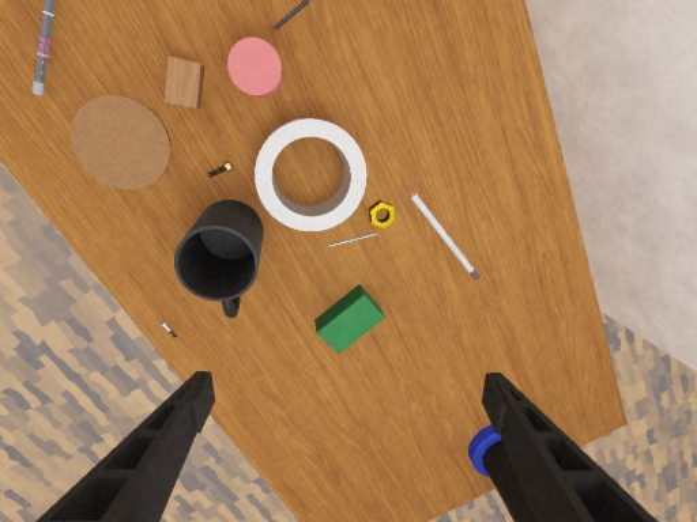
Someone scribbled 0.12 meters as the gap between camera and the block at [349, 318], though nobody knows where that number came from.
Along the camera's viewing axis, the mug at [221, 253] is 0.44 meters out.
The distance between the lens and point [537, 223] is 0.49 meters.
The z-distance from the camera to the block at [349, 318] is 0.46 meters.
